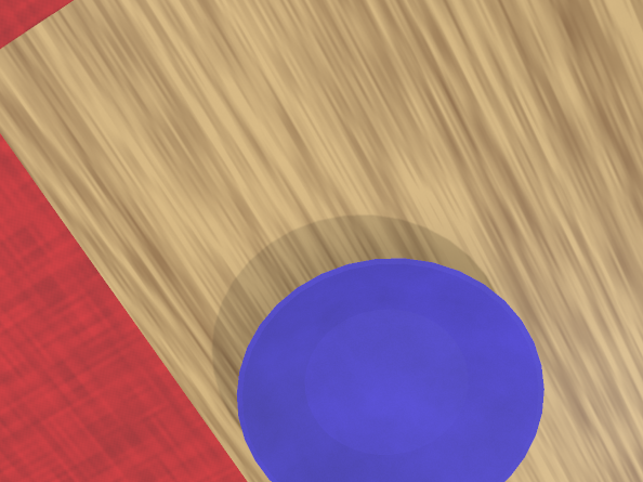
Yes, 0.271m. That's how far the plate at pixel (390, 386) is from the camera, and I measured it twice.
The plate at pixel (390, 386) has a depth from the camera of 0.271m.
